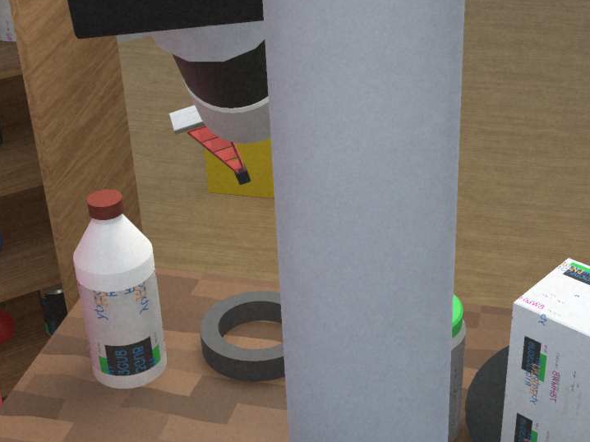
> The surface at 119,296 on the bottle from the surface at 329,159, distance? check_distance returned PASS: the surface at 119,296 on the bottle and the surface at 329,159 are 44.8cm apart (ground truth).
44.8cm
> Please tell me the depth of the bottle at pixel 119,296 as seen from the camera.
77.5cm
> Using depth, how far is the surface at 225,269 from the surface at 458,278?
49.7cm
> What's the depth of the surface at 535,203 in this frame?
239cm
